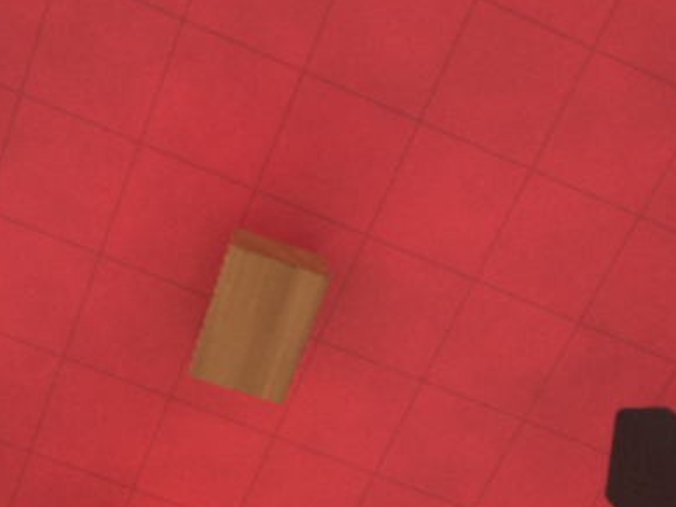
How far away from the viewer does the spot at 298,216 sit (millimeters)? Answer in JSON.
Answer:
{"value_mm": 217}
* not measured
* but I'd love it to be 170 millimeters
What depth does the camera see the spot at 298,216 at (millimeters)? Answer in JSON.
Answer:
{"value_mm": 217}
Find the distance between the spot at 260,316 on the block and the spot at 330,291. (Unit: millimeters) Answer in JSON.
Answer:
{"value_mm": 36}
